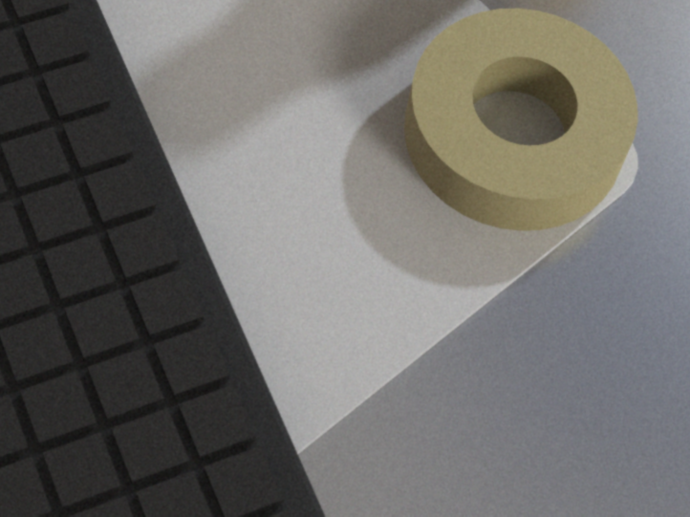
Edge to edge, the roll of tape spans 7 centimetres.
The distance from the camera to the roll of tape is 52 centimetres.
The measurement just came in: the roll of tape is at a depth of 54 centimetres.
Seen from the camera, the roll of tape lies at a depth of 54 centimetres.
